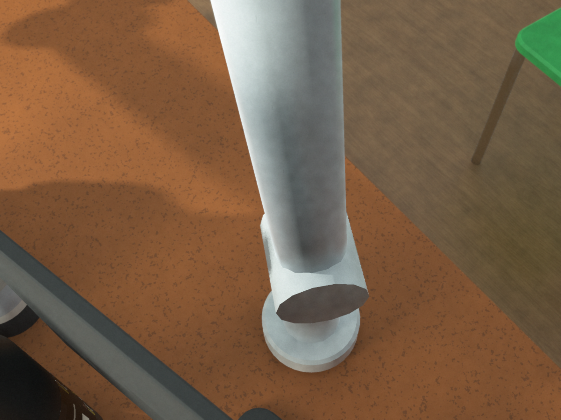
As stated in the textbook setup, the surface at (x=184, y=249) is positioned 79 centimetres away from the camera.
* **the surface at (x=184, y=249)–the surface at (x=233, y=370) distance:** 17 centimetres
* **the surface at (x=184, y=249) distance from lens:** 79 centimetres
